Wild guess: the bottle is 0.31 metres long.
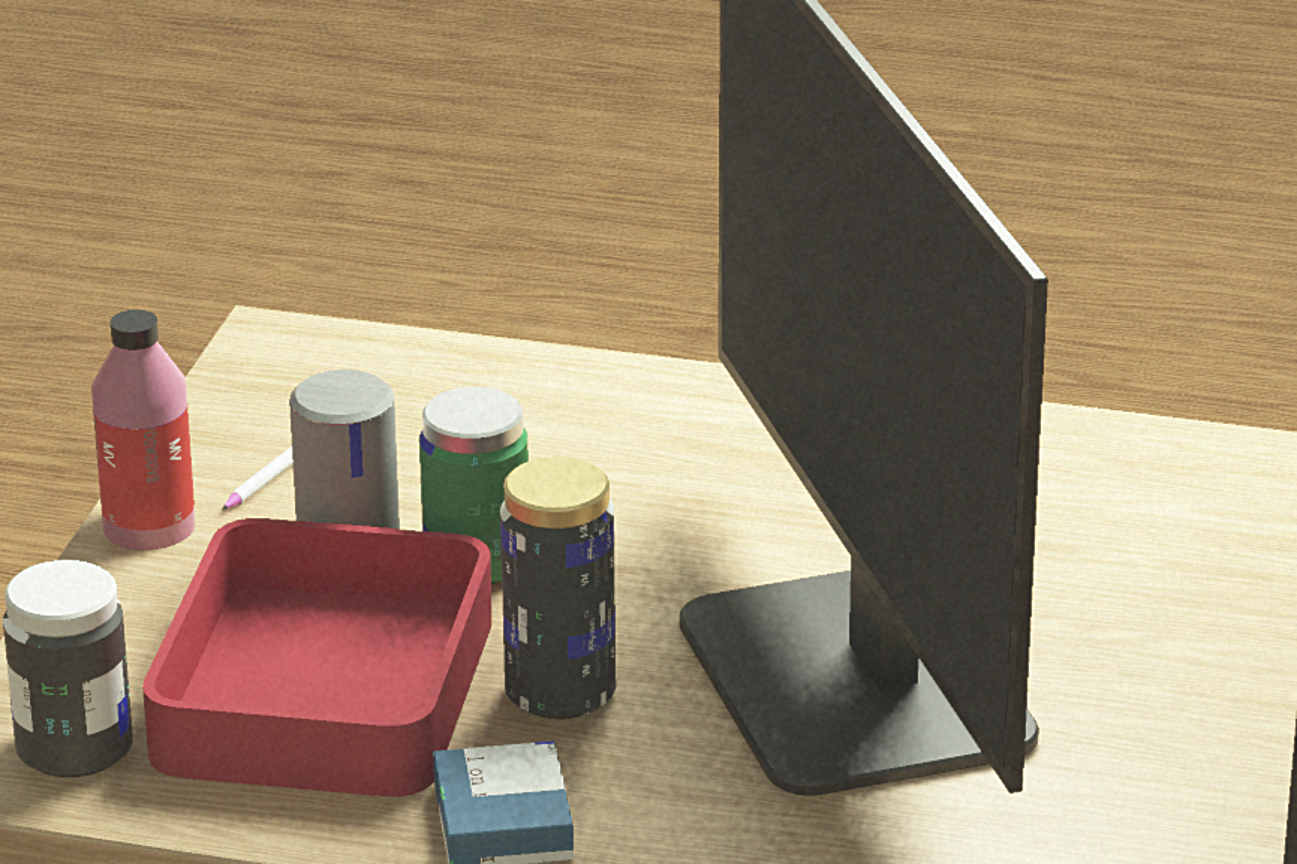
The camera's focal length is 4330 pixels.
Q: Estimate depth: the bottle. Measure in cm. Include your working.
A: True size ≈ 15.9 cm
Edges: (132, 310), (151, 549)
Apparent size = √((151 − 132)² + (549 − 310)²) = 240 px
Depth = focal length × true size / apparent size = 4330 × 15.9 / 240 = 286.9 cm
